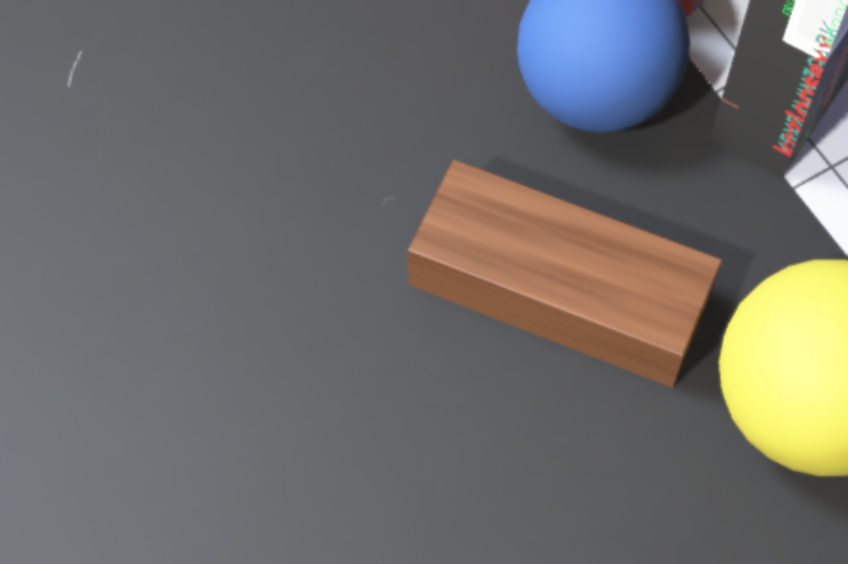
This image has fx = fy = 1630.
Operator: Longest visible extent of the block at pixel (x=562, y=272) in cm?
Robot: Looks like 10.8 cm.
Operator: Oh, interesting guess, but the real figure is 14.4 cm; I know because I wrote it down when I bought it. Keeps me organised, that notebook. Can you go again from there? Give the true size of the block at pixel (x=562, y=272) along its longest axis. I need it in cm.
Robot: 14.4 cm.
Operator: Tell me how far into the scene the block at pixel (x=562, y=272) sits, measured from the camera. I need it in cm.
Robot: Depth: 80 cm.
